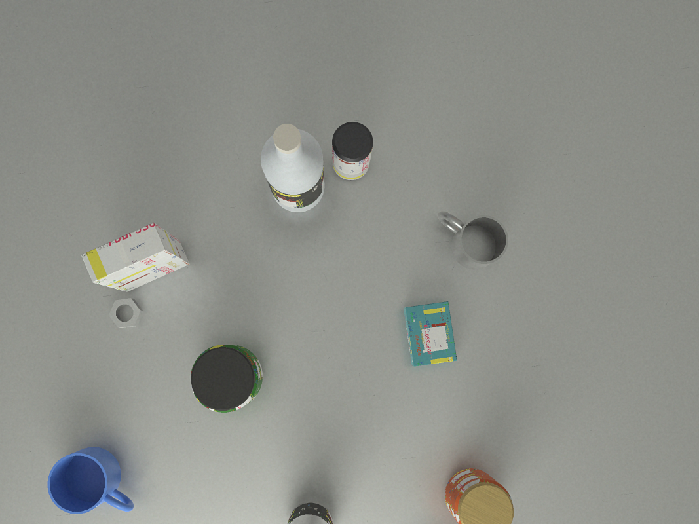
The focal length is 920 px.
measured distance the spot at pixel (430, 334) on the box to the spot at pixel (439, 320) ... 23 millimeters
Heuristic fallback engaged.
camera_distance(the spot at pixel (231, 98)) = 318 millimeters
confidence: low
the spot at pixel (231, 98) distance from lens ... 1313 millimeters
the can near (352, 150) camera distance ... 1173 millimeters
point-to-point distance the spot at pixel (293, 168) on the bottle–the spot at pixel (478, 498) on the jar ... 466 millimeters
